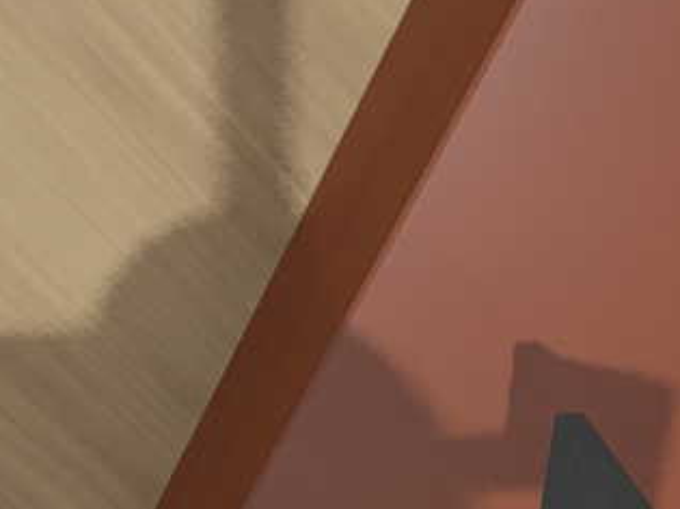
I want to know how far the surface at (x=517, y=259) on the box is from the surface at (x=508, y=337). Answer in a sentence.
The distance is about 13 mm.
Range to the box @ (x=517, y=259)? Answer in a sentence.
Its depth is about 170 mm.
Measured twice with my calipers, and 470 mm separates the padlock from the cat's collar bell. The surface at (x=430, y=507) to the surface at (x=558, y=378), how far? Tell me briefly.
Just about 31 mm.
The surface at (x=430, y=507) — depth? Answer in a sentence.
It's 183 mm away.
